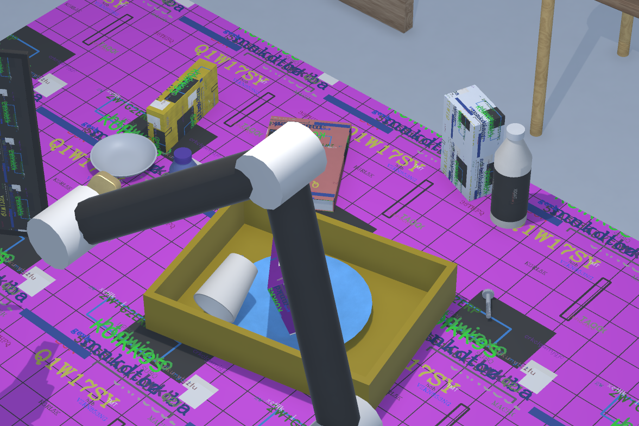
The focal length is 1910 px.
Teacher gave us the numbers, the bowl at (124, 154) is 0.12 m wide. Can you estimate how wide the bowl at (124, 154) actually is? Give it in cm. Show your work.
Actual size = 12.0 cm, as given
Answer: 12.0 cm
